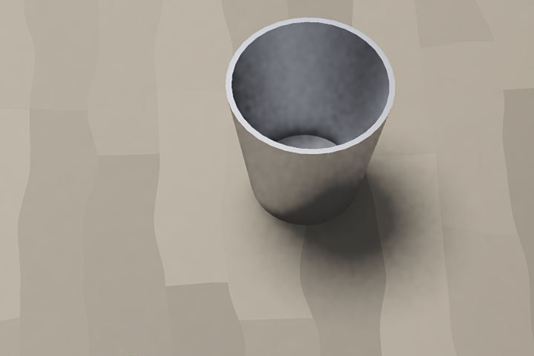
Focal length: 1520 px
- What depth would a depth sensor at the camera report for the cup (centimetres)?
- 87 centimeters
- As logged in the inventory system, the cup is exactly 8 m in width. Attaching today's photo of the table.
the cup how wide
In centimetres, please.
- I think there's been a mix-up: it looks like 8 centimeters, not 8 m.
